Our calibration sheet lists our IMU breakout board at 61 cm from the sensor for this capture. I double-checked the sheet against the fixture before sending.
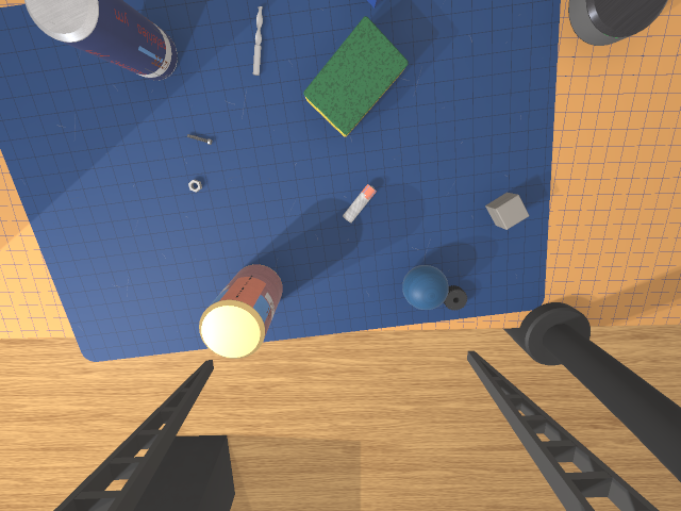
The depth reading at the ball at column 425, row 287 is 39 cm.
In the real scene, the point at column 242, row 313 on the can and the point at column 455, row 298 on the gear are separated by 28.3 cm, point to point.
